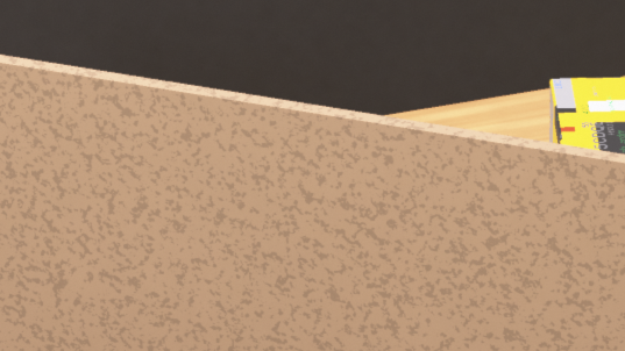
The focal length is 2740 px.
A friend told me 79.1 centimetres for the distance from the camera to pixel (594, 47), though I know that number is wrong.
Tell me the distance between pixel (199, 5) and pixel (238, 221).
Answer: About 48.2 centimetres.
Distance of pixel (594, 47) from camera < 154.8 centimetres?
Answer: Yes.
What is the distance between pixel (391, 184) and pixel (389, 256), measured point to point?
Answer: My estimate is 2.4 centimetres.
